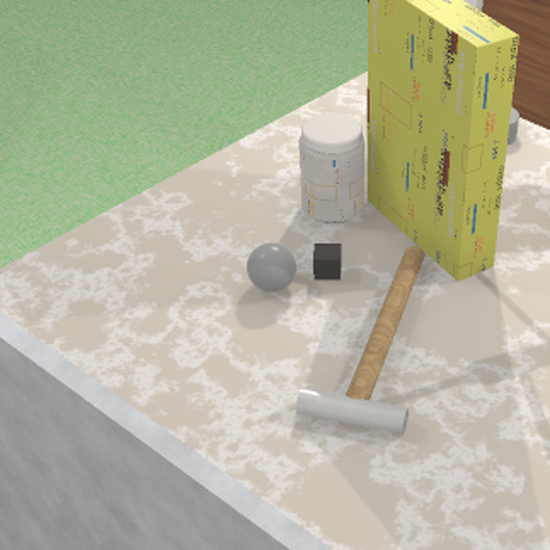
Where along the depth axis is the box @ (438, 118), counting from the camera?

113.2 centimetres.

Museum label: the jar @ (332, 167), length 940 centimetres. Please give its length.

I think there's been a mix-up: it looks like 13.2 centimetres, not 940 centimetres.

